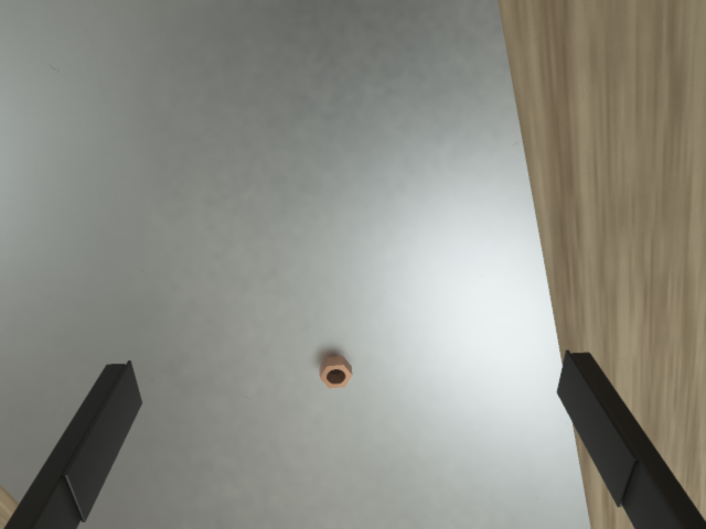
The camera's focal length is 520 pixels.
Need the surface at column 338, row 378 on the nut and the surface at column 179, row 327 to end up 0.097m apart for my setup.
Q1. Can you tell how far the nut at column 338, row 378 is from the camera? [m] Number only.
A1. 0.237

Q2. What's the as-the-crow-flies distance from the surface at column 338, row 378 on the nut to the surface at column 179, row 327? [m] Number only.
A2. 0.074

